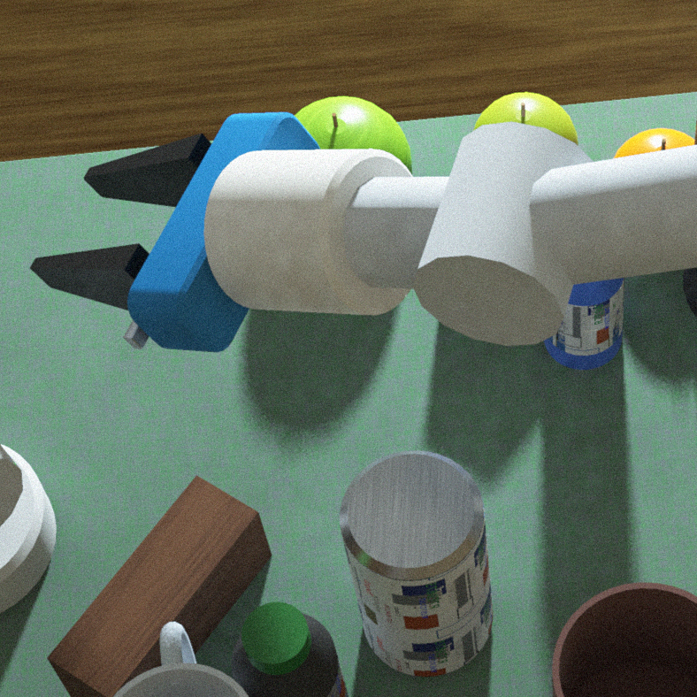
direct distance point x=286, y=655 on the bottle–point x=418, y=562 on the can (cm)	7.2
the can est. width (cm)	6.4
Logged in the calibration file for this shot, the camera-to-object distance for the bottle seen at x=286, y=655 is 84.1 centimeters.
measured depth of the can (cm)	84.1
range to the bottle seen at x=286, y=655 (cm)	84.1
